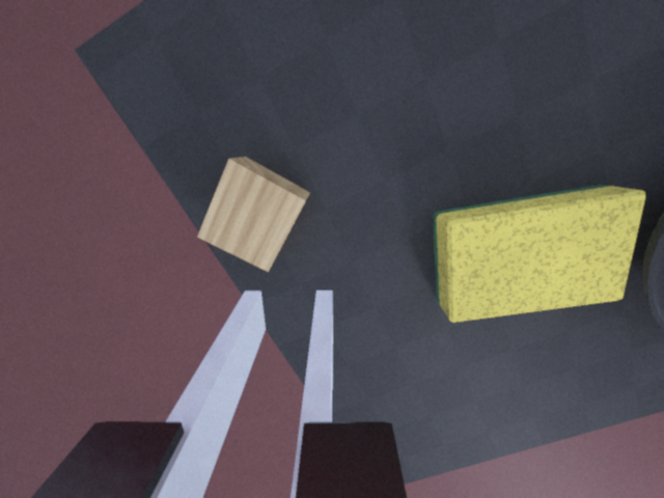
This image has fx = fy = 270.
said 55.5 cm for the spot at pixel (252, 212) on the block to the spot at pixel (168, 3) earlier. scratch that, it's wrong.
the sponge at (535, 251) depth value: 16.1 cm
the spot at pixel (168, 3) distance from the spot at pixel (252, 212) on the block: 11.6 cm
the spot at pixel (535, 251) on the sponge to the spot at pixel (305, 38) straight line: 17.7 cm
